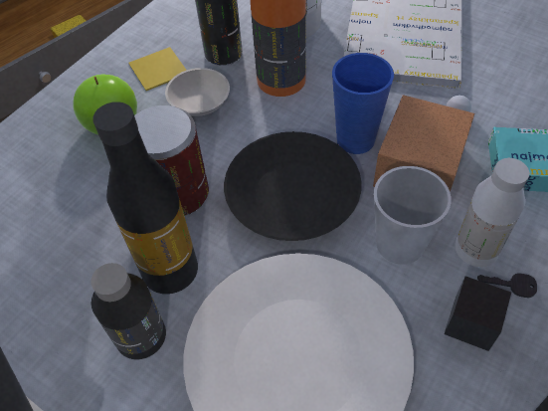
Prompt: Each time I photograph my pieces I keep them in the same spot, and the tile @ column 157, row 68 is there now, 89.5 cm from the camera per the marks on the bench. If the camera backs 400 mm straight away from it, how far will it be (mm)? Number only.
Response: 1295

